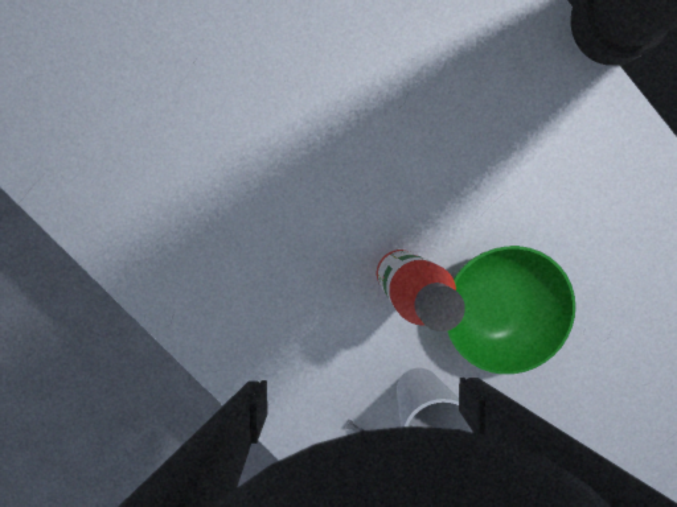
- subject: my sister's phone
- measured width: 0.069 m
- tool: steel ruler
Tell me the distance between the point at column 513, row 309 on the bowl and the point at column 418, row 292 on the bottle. 0.195 m
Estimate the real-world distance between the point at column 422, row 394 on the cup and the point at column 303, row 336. 0.135 m
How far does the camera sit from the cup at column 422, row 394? 0.326 m
